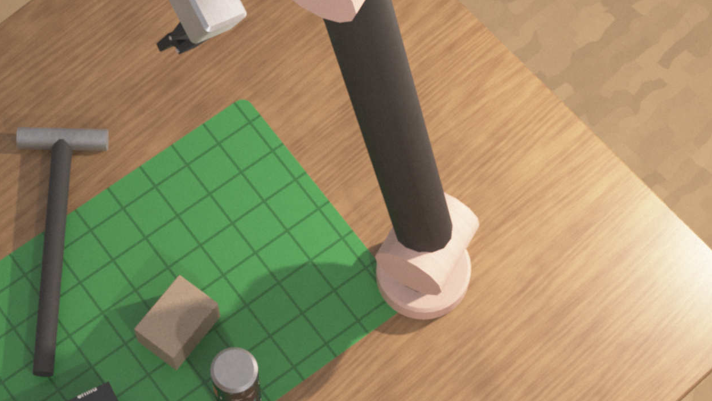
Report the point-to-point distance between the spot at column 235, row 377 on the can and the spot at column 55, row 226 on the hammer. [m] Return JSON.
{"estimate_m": 0.33}
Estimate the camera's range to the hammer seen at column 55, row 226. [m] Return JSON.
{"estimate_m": 2.32}
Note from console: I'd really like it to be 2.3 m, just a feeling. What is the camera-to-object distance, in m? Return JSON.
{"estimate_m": 2.32}
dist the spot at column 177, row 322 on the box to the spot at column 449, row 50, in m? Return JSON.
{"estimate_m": 0.5}
